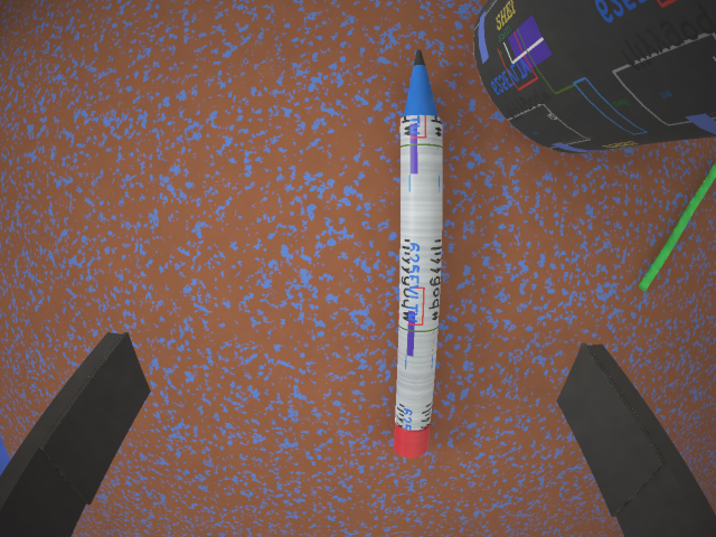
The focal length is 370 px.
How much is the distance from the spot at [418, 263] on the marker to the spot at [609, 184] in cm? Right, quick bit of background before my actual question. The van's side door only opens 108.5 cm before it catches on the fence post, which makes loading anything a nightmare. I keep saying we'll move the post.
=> 8.3 cm
